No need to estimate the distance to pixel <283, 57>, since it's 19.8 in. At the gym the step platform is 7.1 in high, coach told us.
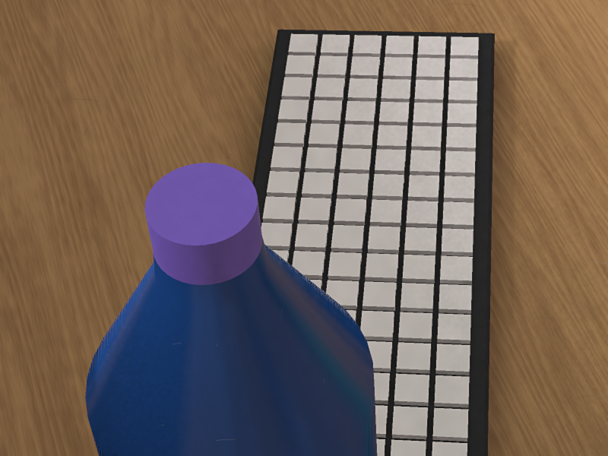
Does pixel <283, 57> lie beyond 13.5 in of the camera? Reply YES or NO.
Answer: YES
